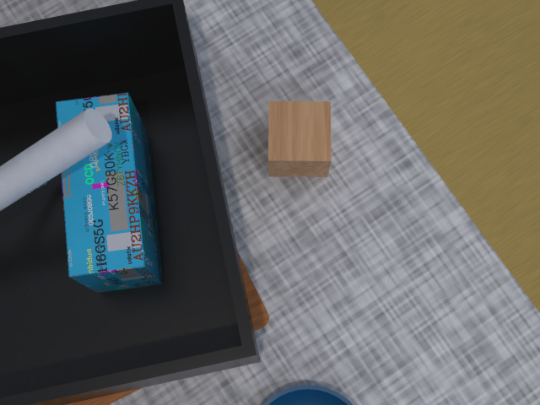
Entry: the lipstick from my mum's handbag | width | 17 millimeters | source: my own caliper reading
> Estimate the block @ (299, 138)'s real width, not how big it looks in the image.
47 millimeters
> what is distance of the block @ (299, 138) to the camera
638 millimeters
